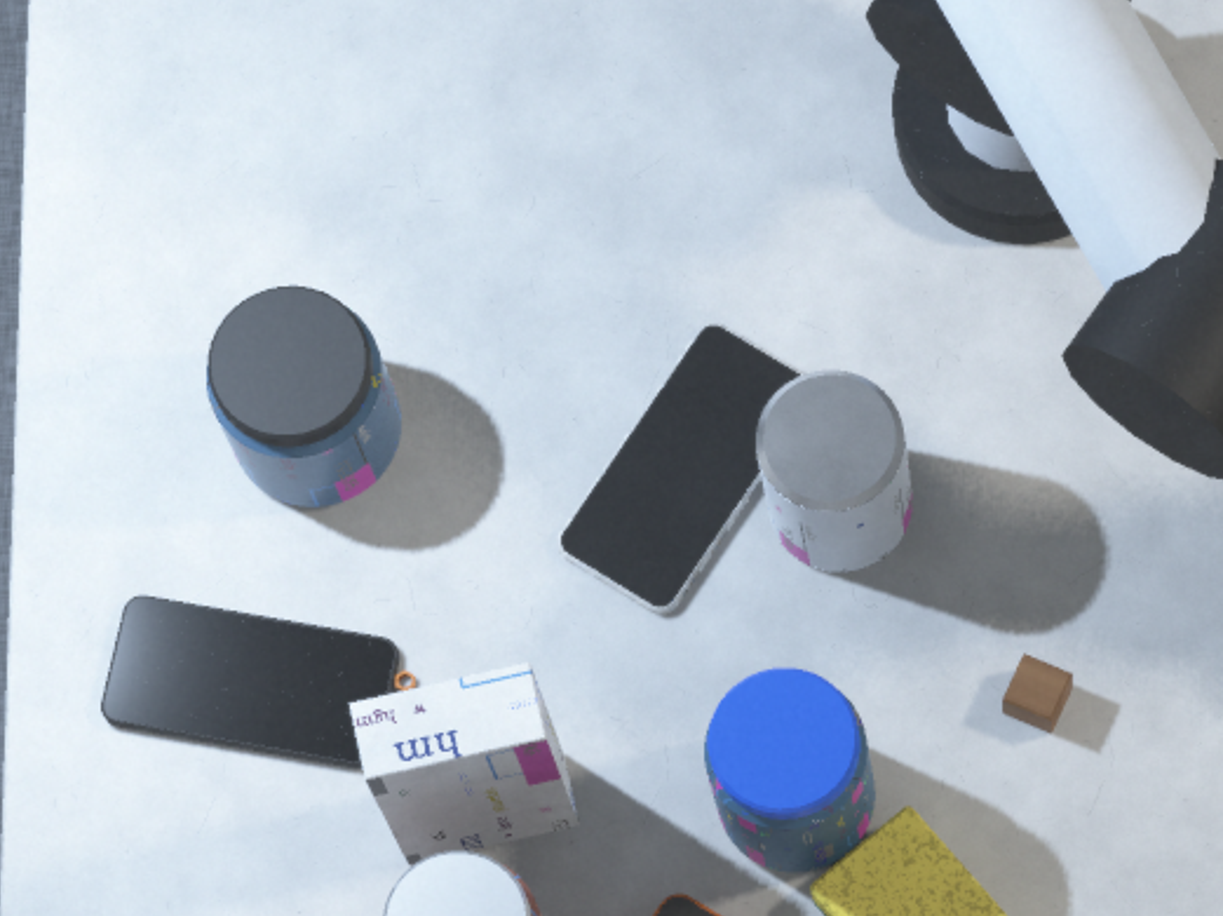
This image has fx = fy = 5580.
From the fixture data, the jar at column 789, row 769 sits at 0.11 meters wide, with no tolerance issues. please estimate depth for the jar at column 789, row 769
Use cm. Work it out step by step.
Real size ~ 11.0 cm (as stated)
Edges: (712, 785), (866, 754)
Size in pixels = sqrt((866 - 712)**2 + (785 - 754)**2) = 157 px
Distance = focal length * real size / size in pixels = 5580 * 11.0 / 157 = 391.0 cm
